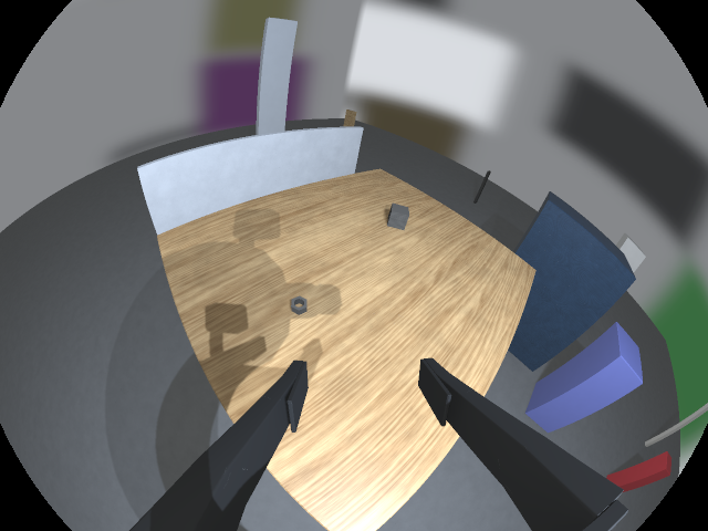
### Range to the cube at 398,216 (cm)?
Around 58.7 centimeters.

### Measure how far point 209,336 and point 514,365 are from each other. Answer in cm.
Around 153.1 centimeters.

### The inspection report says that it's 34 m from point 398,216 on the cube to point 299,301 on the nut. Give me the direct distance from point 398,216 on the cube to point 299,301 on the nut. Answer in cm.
Roughly 33.6 centimeters. The 34 m figure must have the wrong number or unit.

